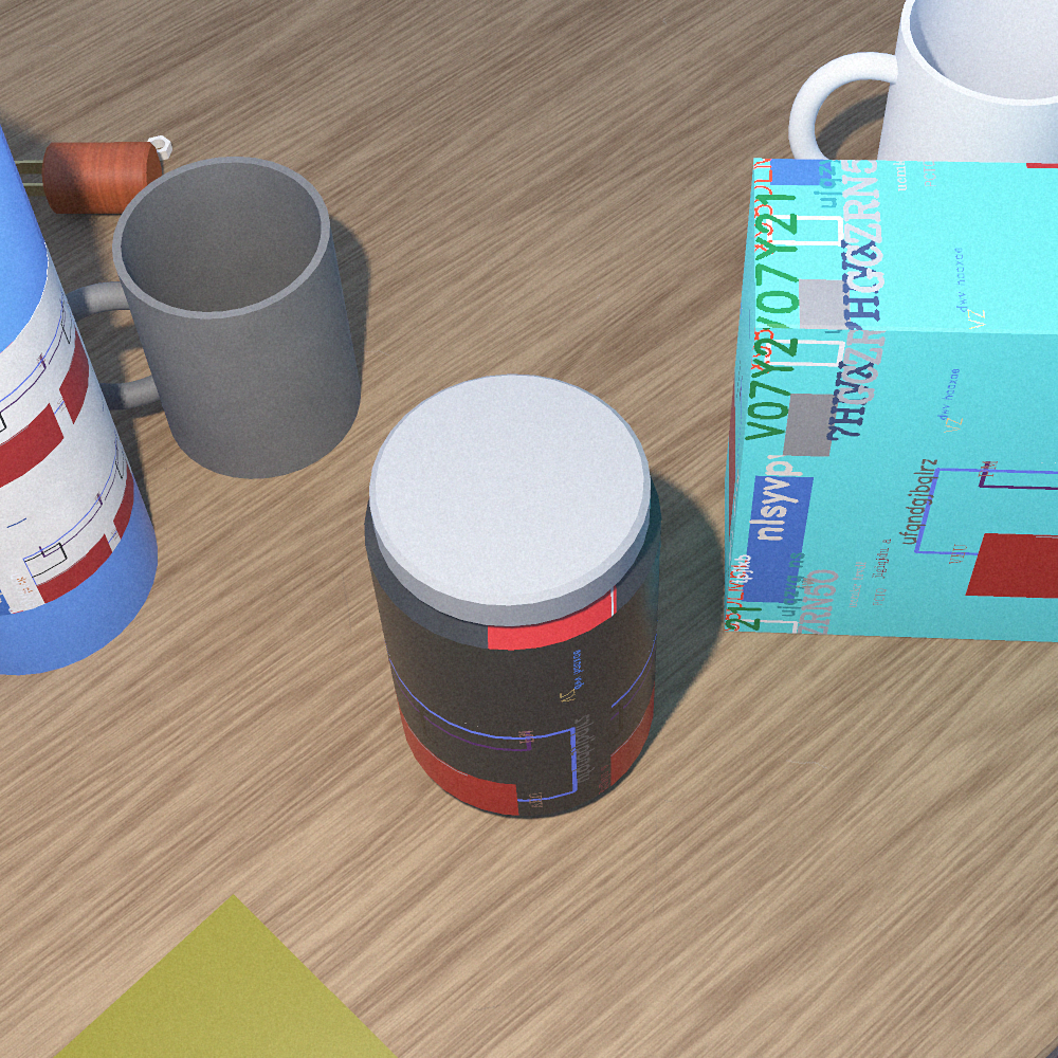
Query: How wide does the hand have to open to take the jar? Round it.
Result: 8 centimeters
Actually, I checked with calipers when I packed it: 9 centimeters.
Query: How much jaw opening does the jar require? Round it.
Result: 9 centimeters
